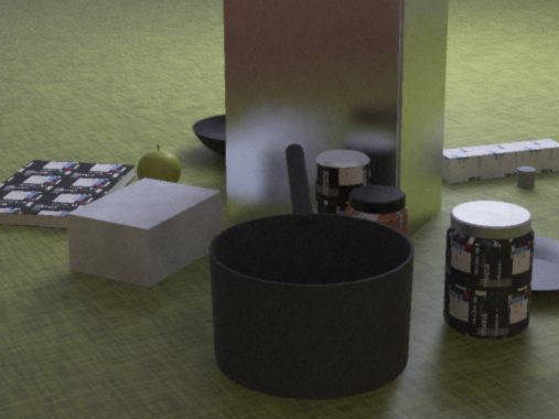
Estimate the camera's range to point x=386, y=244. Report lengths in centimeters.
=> Approximately 122 centimetres
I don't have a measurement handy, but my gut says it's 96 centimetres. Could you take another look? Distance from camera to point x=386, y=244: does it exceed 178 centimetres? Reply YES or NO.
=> NO
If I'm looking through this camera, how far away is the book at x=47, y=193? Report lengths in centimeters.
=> Approximately 163 centimetres
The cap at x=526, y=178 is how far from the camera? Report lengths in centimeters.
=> Approximately 169 centimetres
